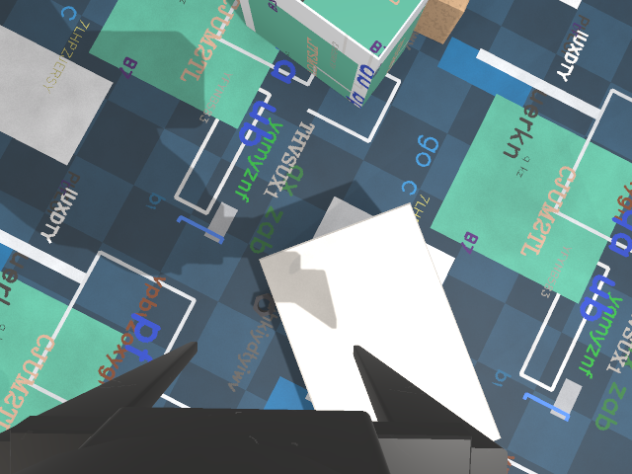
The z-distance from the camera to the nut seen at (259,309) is 23 cm.
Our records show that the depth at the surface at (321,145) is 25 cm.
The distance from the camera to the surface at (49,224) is 24 cm.
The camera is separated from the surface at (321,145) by 25 cm.
